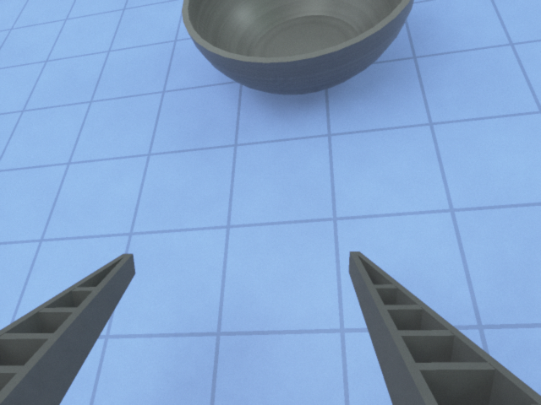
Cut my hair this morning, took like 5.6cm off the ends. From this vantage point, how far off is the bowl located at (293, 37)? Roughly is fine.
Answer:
About 23cm.
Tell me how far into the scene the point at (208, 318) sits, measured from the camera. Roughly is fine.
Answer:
About 16cm.
